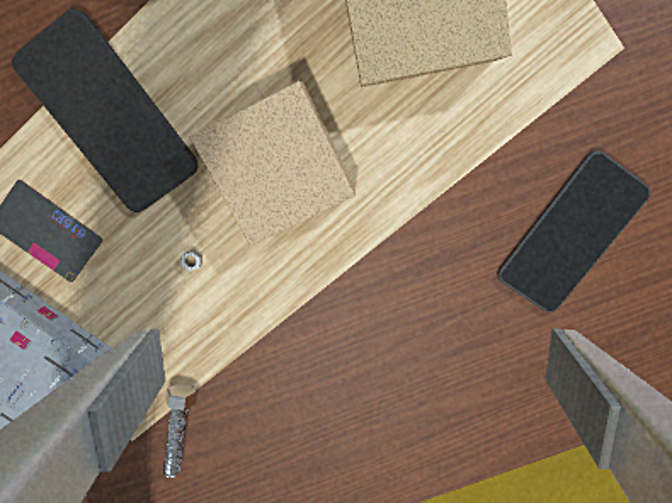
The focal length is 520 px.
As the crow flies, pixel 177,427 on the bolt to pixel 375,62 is 377mm.
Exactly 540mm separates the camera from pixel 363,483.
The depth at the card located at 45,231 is 477mm.
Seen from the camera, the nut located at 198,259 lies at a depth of 469mm.
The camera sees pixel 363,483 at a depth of 540mm.
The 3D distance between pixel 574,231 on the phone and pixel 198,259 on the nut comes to 334mm.
